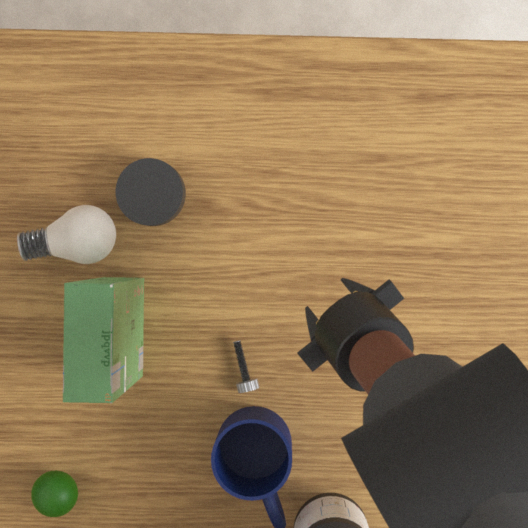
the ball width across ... 1.5 in.
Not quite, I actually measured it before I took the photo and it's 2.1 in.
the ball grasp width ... 2.1 in.
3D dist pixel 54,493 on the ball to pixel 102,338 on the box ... 11 in.
